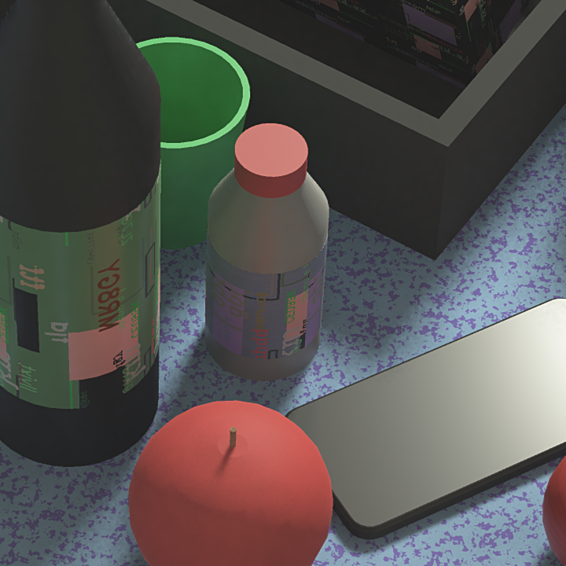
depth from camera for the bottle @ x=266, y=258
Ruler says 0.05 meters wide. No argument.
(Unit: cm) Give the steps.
Actual span = 5.0 cm (as stated)
Edge pixels: (207, 250), (325, 254)
Apparent span = √((325 - 207)² + (254 - 250)²) = 118 px
Focal length ≈ 2980 px
Distance from the camera = focal length × actual span / apparent span = 2980 × 5.0 / 118 = 126.3 cm
